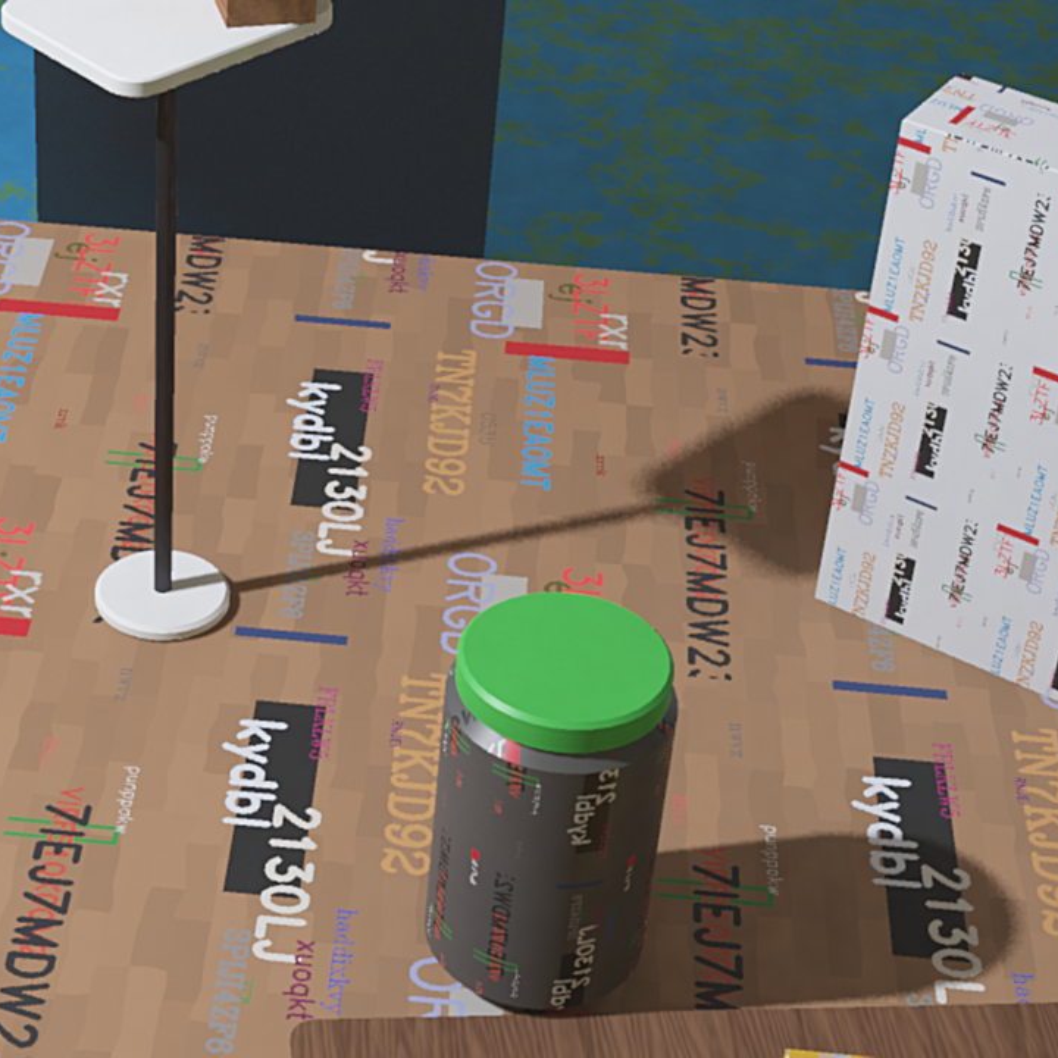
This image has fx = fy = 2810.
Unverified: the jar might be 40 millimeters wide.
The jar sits 1034 millimeters from the camera.
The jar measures 86 millimeters across.
